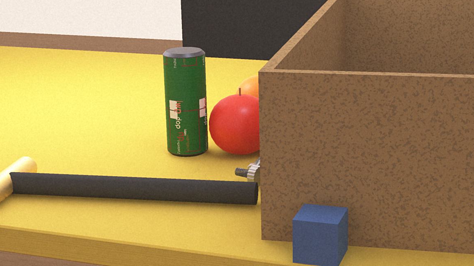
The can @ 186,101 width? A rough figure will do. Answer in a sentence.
Measured across, the can @ 186,101 comes to 5 cm.

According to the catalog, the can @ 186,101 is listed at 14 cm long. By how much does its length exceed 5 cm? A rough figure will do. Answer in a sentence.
It works out to 9 cm.

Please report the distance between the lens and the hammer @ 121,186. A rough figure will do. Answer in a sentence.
The camera depth at the hammer @ 121,186 is 100 cm.

